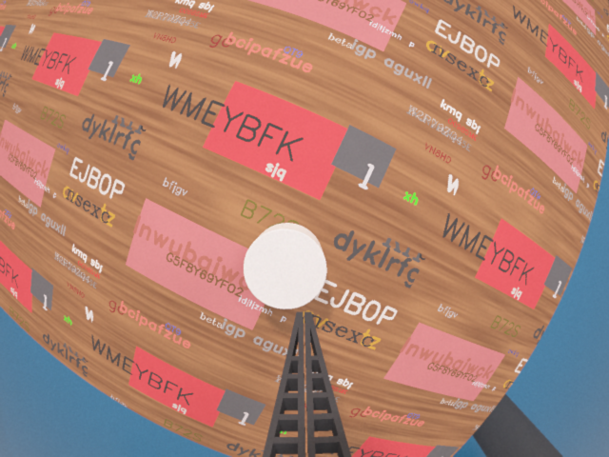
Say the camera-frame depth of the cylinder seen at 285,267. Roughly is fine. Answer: approximately 14 cm
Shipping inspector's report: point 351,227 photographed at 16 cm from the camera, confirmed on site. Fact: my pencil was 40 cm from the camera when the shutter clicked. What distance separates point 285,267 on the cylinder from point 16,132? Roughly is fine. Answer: approximately 25 cm
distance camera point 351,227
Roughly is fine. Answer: 16 cm
